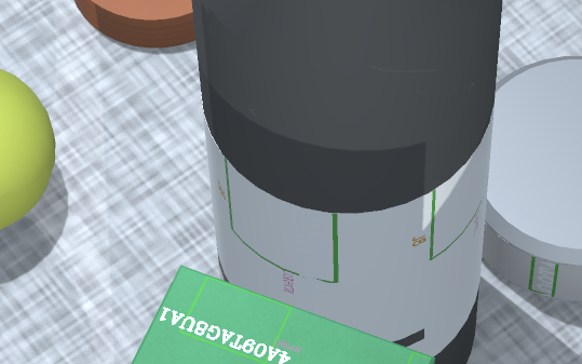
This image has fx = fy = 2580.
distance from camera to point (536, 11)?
38.2 in
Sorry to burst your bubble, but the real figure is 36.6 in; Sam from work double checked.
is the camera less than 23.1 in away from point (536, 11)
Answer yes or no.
no
